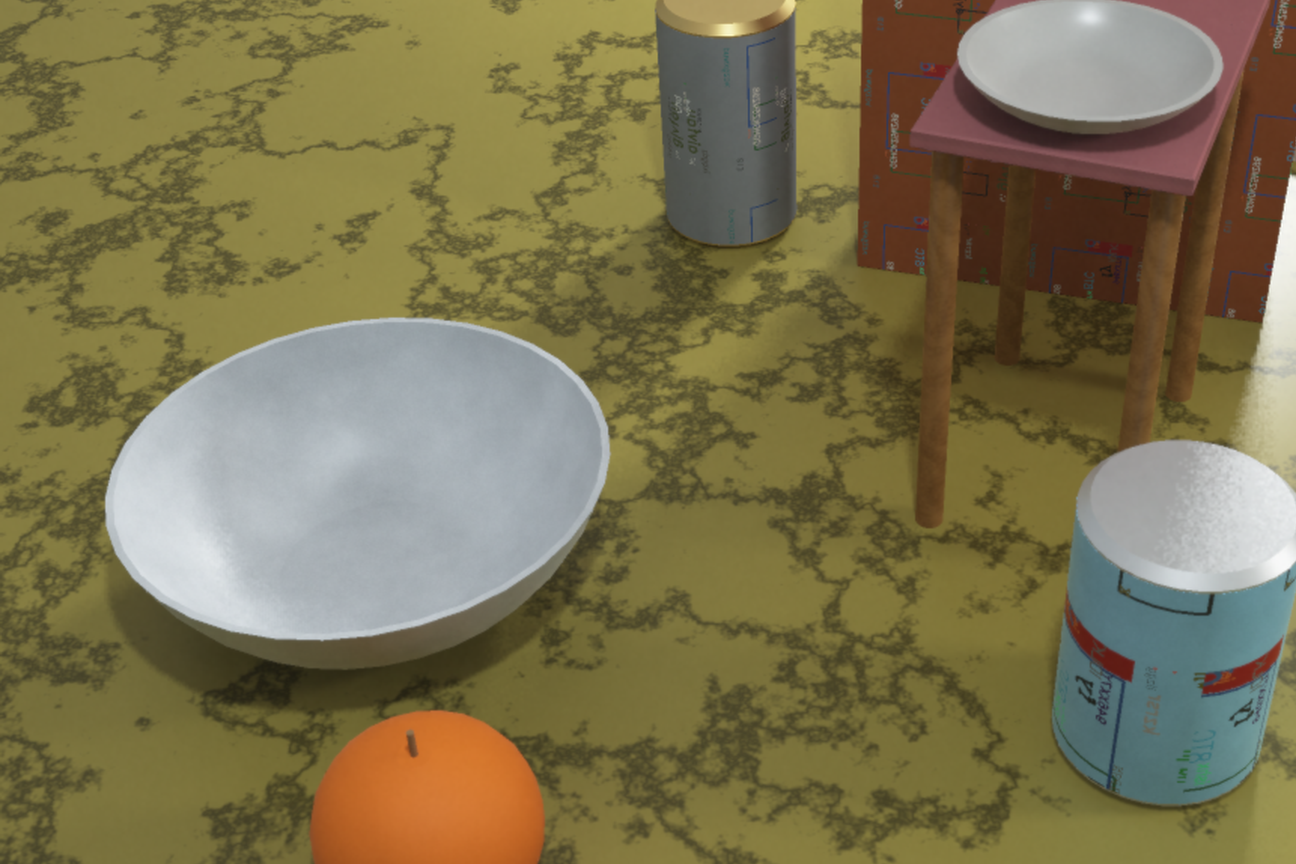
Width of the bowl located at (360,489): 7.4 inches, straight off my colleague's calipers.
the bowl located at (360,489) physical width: 7.4 inches.
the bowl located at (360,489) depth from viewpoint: 31.3 inches.
